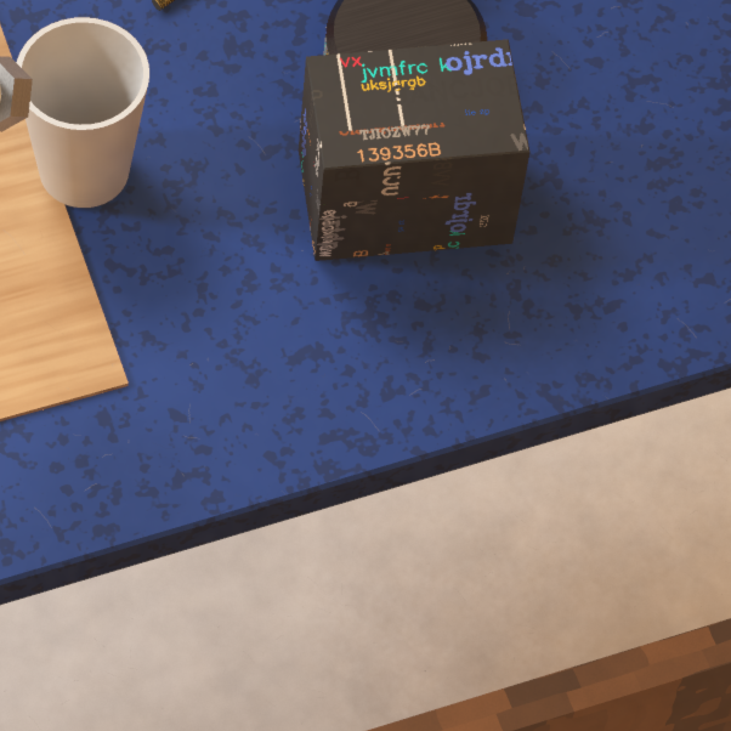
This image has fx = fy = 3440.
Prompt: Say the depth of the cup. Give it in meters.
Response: 1.78 metres

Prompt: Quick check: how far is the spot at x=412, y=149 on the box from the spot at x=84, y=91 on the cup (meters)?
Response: 0.18 metres

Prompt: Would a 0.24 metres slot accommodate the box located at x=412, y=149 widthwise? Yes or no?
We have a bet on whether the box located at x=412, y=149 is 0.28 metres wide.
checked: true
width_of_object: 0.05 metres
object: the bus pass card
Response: Yes

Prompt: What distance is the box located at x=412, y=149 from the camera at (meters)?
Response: 1.7 metres

